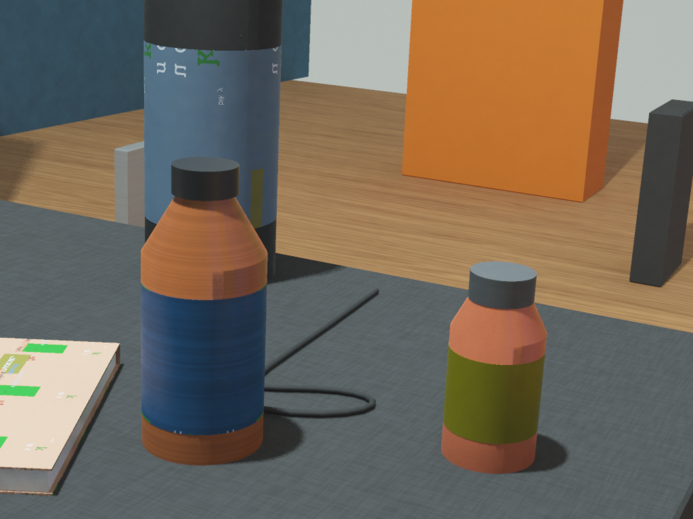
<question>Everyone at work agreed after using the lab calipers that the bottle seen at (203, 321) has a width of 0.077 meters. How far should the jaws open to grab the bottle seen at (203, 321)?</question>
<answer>You said it's 0.077 meters.</answer>
